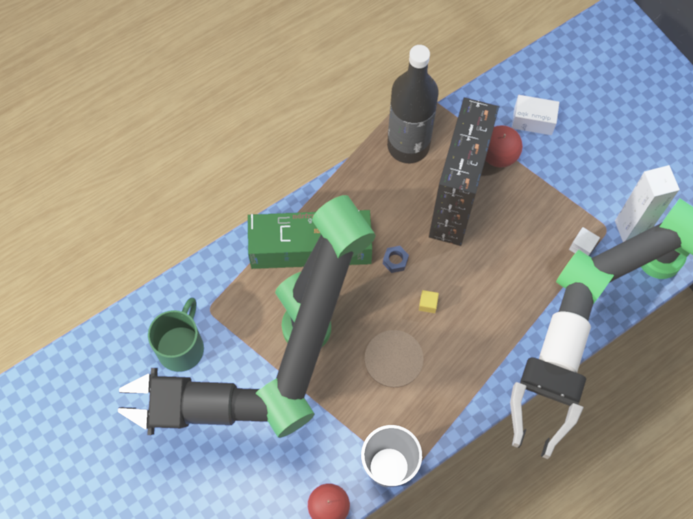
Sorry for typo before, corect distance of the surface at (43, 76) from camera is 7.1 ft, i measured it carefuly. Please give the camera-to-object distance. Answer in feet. 7.1 ft
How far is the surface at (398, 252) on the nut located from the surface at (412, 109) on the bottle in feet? 0.7 ft
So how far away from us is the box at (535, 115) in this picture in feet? 5 ft
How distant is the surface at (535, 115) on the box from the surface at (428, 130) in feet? 0.6 ft
